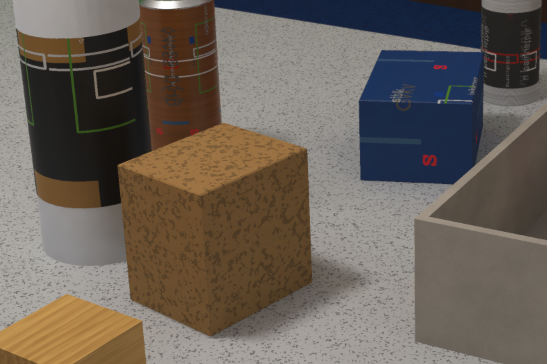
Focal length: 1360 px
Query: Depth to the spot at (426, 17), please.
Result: The camera is 369.4 cm from the spot at (426, 17).
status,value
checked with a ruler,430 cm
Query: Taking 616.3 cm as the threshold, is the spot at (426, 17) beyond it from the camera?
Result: no
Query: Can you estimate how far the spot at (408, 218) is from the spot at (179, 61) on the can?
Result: I get 22.1 cm.
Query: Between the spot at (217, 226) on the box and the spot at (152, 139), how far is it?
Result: I get 27.4 cm.
